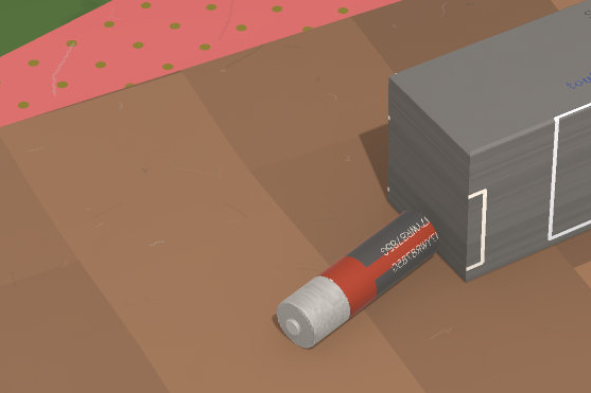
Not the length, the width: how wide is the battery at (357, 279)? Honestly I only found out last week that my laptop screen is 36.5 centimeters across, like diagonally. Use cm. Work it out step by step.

Depth ~ 67.8 cm
Endpoints: (342, 257), (373, 299)
Size in the image = sqrt((373 - 342)**2 + (299 - 257)**2) = 52 px
Focal length ~ 2550 px
Physical size = depth * size in the image / focal length = 67.8 * 52 / 2550 = 1.4 cm
